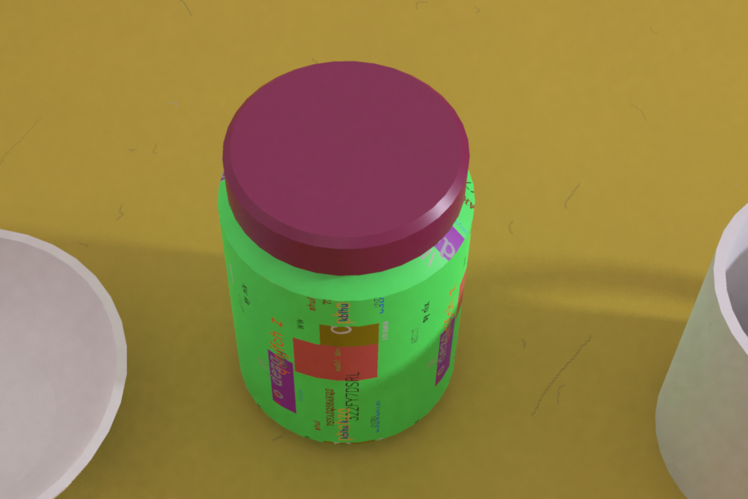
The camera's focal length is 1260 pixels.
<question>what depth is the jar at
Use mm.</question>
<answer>297</answer>
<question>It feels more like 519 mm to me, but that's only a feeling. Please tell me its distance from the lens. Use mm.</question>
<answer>297</answer>
